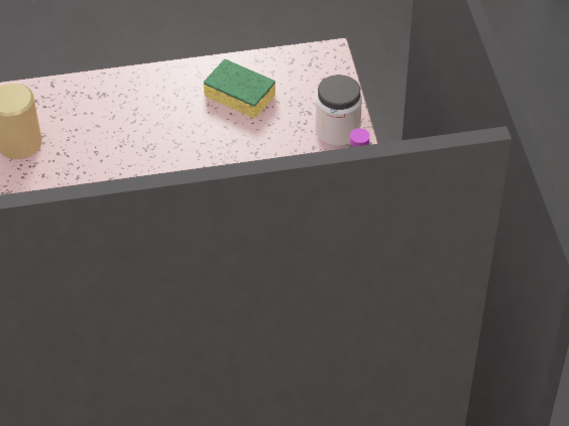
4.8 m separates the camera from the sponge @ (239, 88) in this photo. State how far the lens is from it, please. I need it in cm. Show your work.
Distance ≈ 480.0 cm (from the question)
Answer: 480.0 cm
